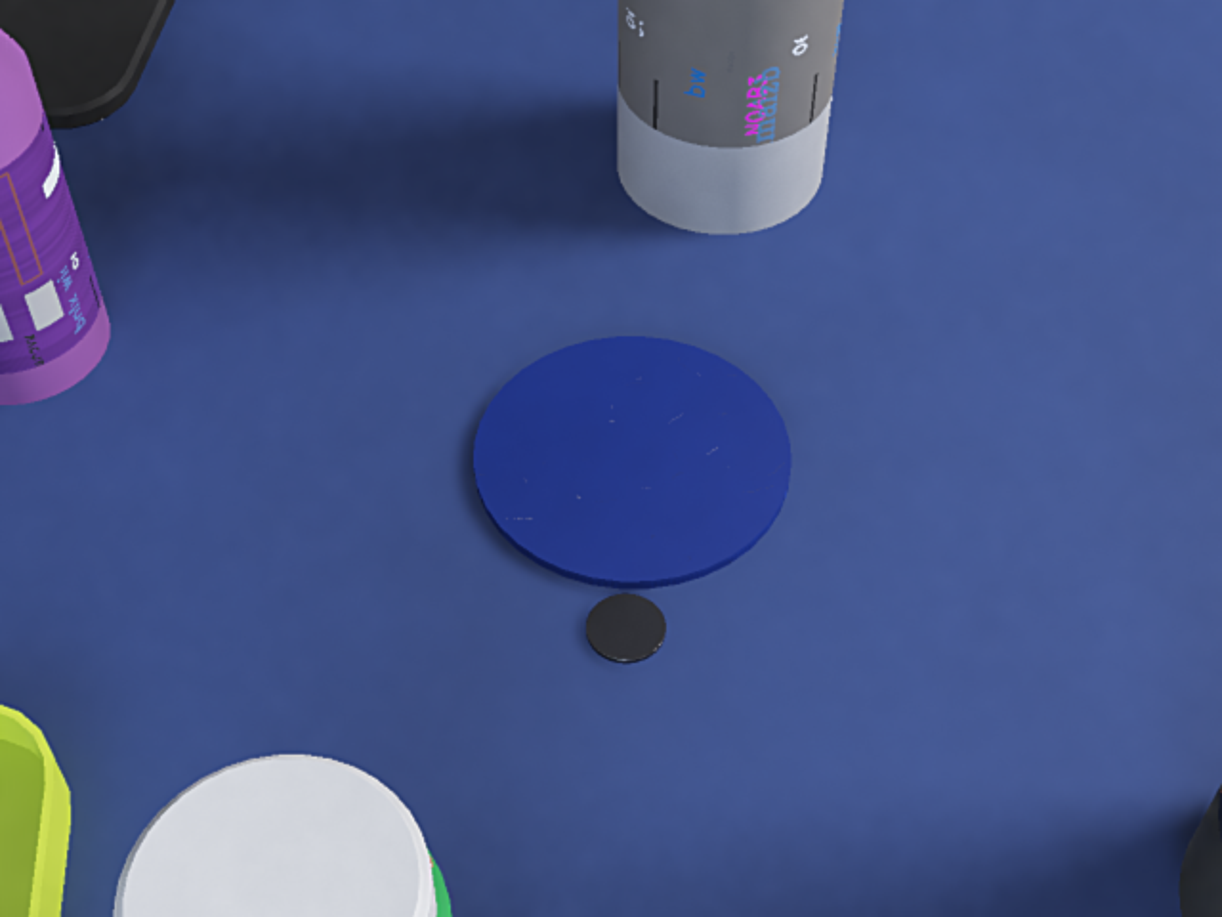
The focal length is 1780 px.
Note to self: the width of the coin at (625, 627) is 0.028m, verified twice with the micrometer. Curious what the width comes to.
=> 0.028m, as you mentioned.
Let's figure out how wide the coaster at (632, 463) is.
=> 0.121m wide.
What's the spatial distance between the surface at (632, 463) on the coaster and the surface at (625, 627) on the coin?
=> 0.074m
